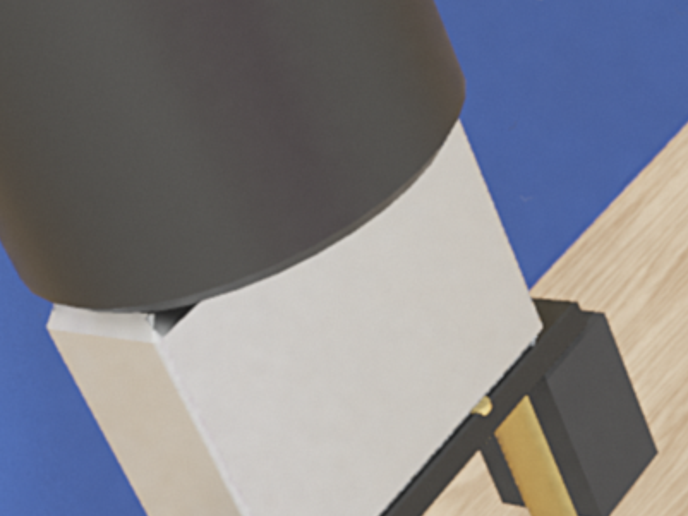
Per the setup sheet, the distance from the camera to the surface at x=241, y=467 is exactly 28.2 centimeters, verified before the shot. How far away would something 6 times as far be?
That comes to 169.2 centimeters.
